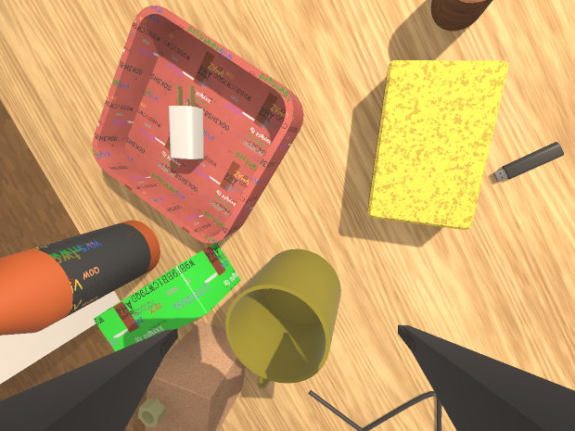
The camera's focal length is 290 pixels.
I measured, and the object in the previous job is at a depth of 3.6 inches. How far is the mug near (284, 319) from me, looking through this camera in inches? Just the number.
12
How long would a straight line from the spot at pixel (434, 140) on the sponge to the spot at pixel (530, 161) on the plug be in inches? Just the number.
3.2
